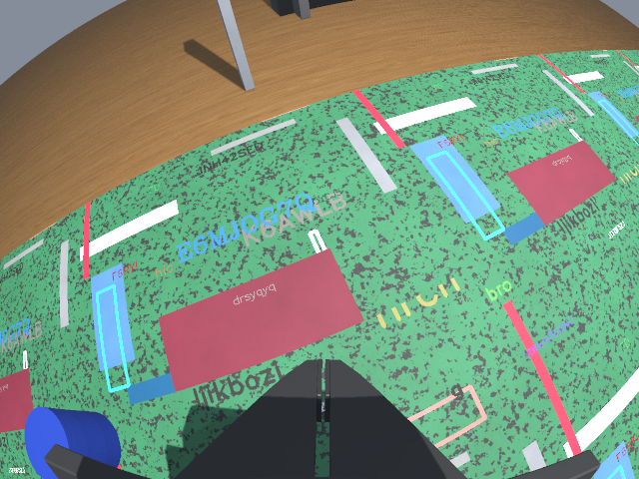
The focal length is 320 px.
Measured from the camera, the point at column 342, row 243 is 17 centimetres away.
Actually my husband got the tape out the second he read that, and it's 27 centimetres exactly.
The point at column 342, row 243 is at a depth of 27 centimetres.
